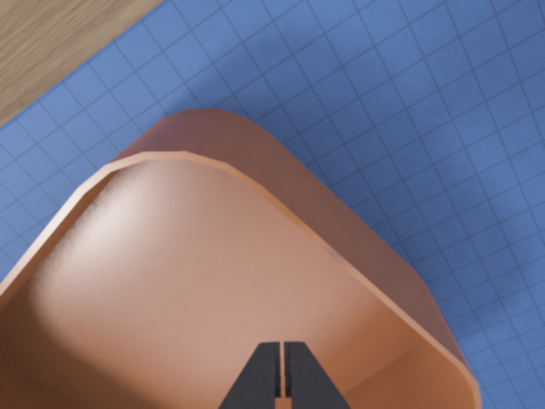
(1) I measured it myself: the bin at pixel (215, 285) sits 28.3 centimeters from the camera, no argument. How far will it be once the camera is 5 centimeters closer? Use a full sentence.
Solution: That comes to 23.3 centimeters.
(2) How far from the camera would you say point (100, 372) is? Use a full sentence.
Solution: The z-distance from the camera to point (100, 372) is 32.3 centimeters.
